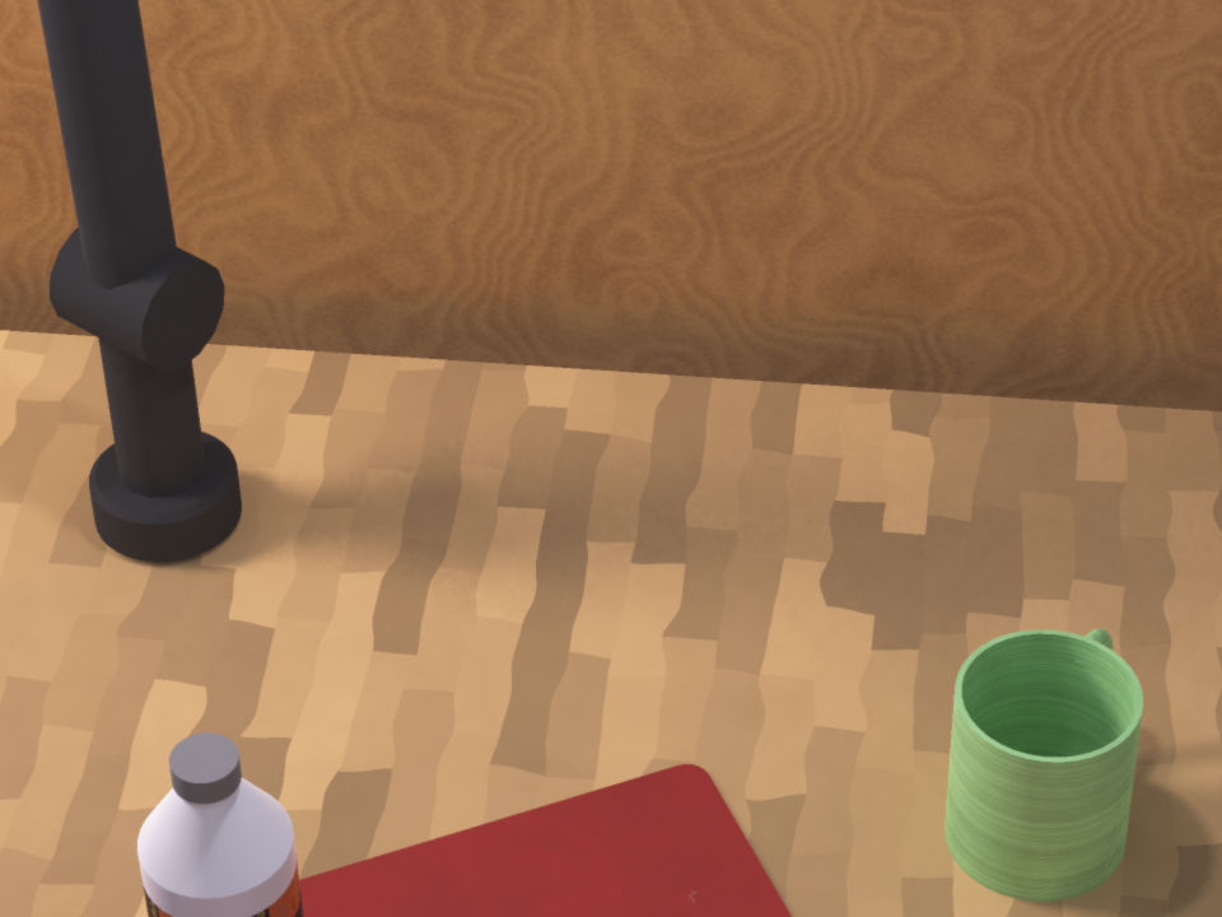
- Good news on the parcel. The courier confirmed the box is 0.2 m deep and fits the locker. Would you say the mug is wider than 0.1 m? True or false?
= False.
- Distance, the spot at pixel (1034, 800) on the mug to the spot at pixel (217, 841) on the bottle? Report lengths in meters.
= 0.38
